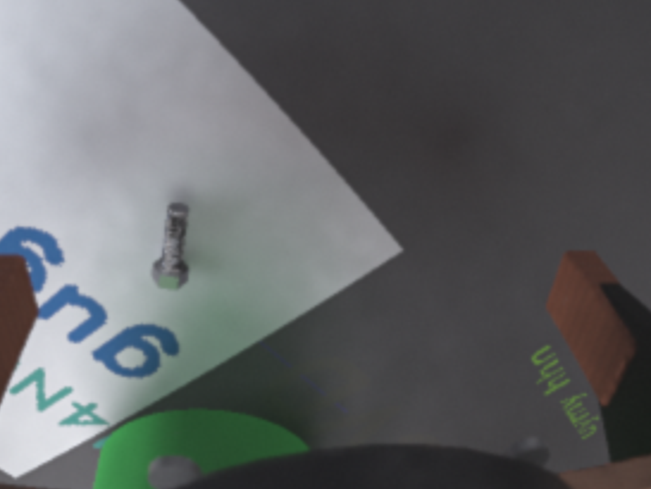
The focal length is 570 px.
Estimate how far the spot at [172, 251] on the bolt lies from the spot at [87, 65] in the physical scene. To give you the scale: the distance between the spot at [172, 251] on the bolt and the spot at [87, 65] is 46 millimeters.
46 millimeters
